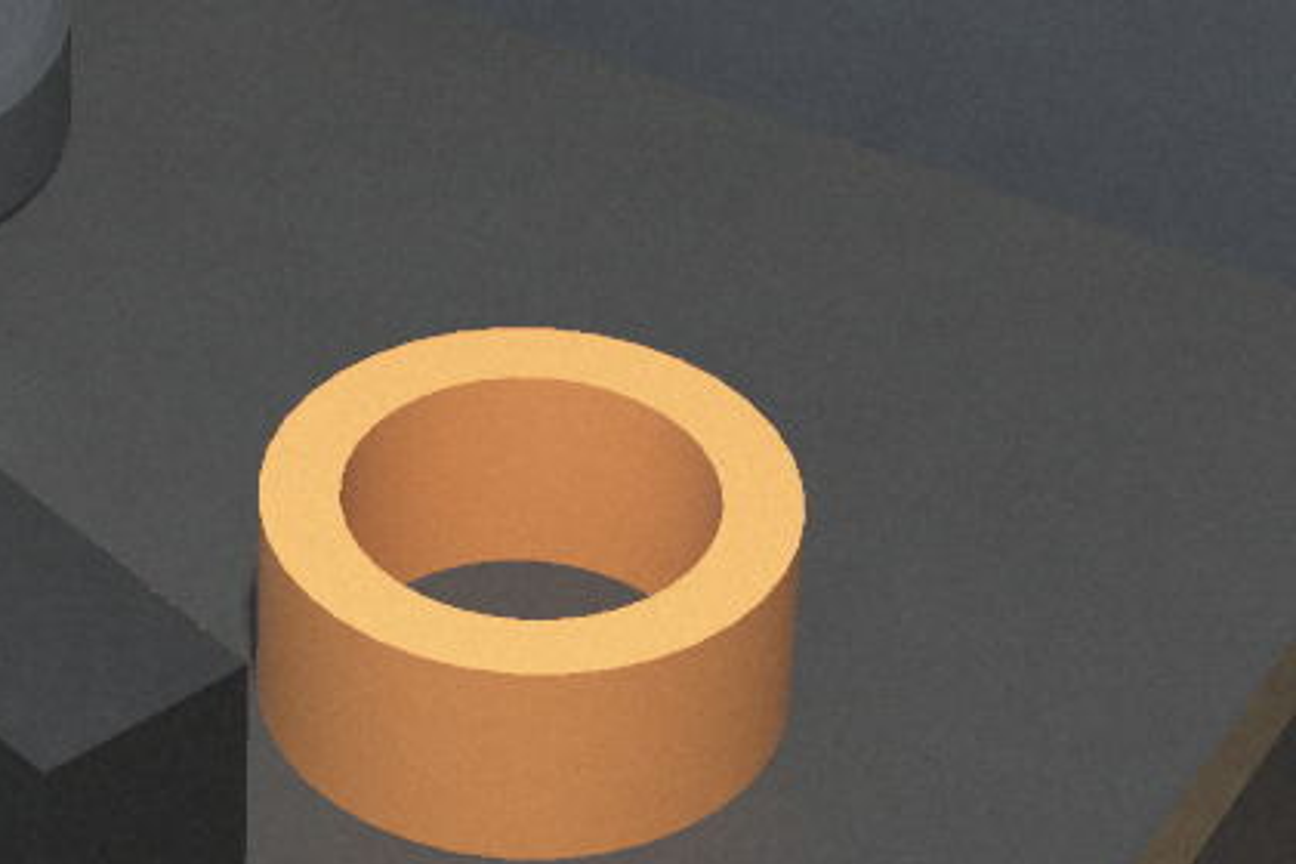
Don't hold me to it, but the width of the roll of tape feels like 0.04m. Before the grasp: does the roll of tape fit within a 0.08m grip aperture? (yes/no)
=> No.
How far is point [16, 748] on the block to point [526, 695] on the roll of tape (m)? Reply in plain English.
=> Straight-line distance, point [16, 748] on the block to point [526, 695] on the roll of tape: 0.11m.
